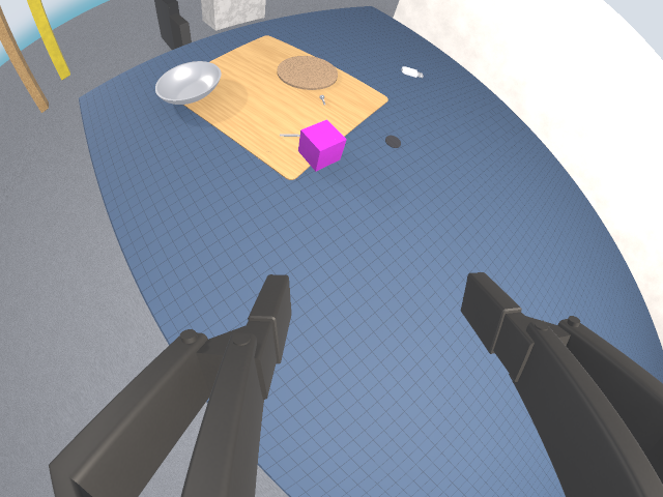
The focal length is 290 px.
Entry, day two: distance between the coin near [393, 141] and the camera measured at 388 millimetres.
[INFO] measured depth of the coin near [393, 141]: 388 millimetres
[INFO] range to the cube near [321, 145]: 312 millimetres
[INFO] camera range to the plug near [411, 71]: 466 millimetres
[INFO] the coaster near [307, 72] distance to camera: 413 millimetres
